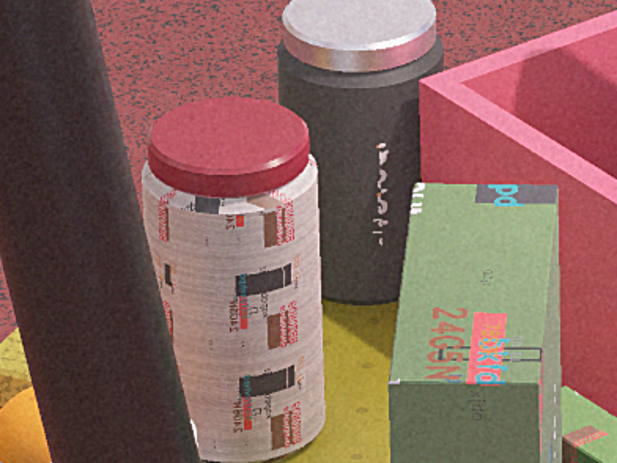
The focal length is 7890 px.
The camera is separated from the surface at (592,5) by 5.35 m.
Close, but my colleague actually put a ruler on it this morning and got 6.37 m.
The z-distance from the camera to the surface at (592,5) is 6.37 m.
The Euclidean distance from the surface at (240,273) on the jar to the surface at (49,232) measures 0.54 m.
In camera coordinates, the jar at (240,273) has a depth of 4.16 m.
